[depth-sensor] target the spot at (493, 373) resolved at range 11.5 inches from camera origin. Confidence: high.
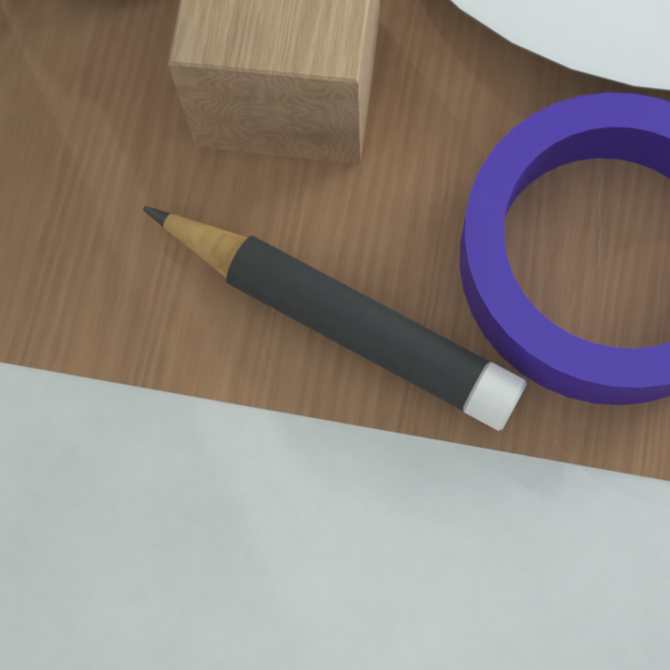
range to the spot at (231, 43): 11.2 inches
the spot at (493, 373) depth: 11.5 inches
